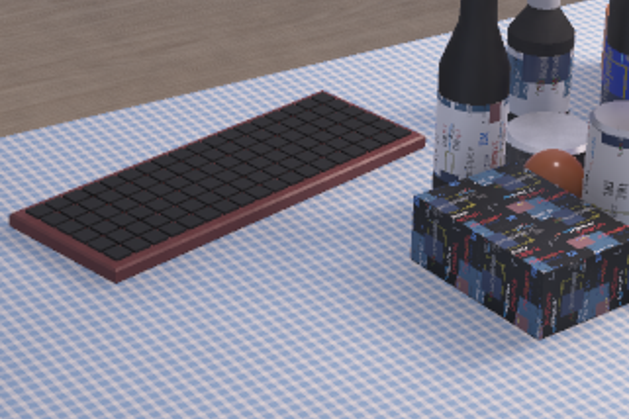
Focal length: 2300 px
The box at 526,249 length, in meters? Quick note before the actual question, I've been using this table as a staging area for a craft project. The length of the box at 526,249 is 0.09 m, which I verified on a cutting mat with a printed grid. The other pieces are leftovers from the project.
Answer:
0.09
